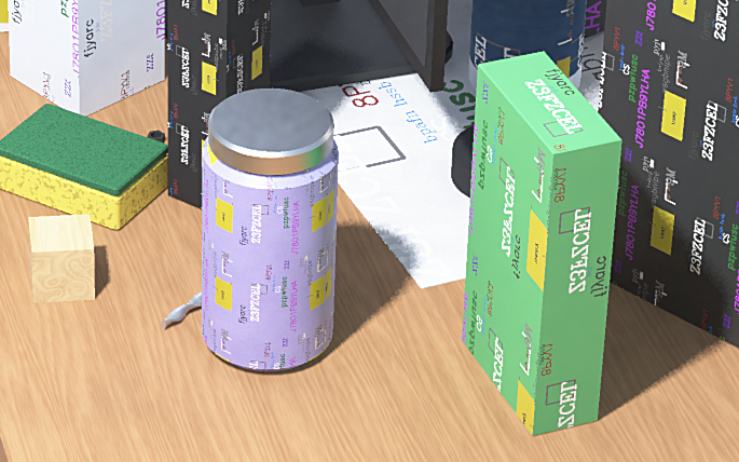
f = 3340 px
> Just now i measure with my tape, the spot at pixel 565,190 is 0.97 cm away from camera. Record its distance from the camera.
Roughly 170 cm. The 0.97 cm figure must have the wrong number or unit.
